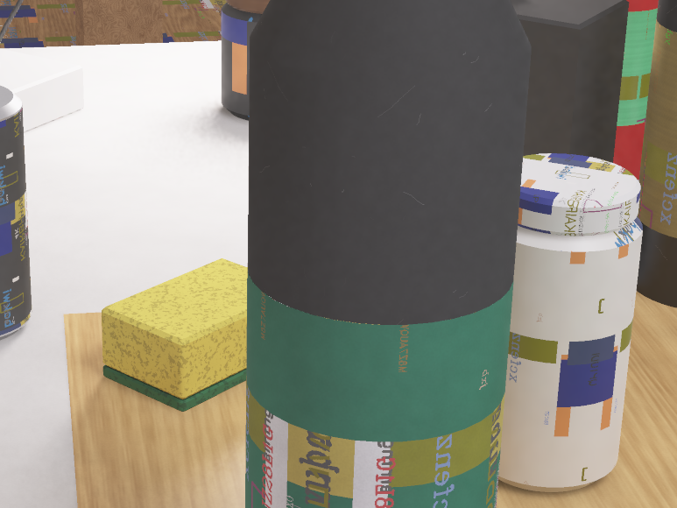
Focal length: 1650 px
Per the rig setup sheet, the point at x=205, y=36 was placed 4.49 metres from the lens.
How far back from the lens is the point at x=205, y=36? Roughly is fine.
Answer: 4.49 metres.
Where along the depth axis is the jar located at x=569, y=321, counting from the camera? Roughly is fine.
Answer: 0.68 metres.
